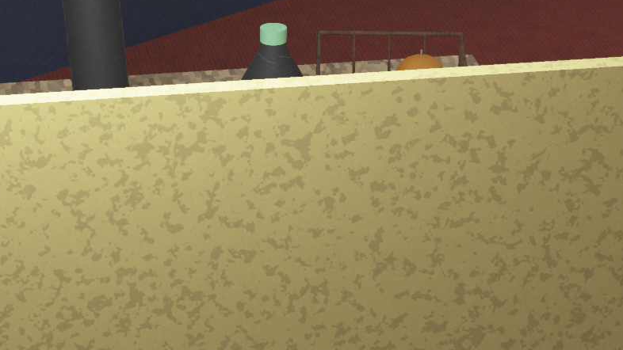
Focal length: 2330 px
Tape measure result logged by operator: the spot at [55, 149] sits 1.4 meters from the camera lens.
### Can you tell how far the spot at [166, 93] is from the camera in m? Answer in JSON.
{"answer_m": 1.4}

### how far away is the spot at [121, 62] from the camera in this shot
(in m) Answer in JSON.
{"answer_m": 1.84}

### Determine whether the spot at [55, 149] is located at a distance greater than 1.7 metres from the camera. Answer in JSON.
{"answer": false}

